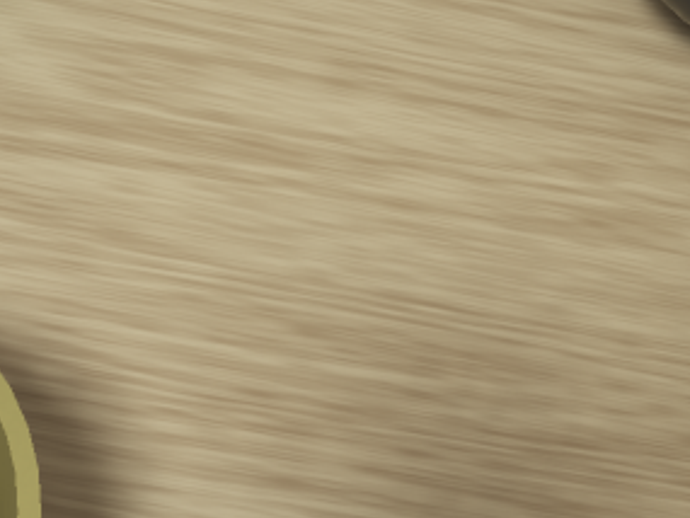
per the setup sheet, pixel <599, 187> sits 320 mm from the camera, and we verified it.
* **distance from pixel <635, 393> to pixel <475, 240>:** 45 mm
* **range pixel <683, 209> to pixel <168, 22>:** 117 mm
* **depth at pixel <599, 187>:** 320 mm
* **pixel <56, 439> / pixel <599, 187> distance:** 127 mm
